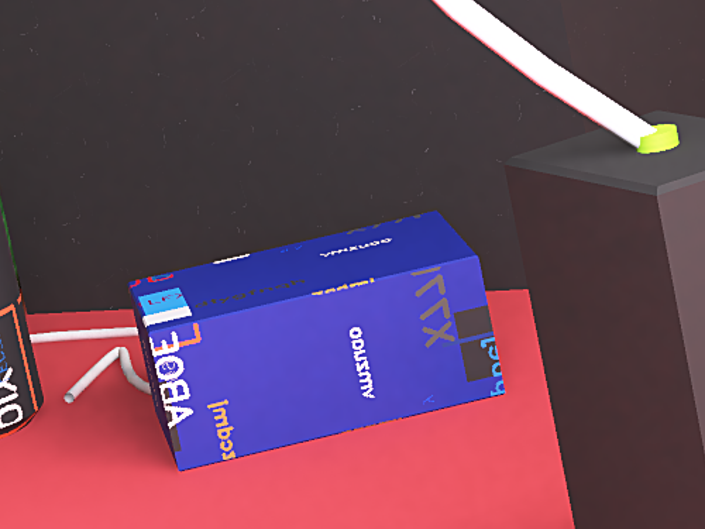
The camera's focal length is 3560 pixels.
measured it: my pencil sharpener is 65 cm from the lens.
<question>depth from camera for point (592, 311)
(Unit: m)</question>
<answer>1.06</answer>
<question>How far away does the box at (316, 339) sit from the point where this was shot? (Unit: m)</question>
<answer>1.342</answer>
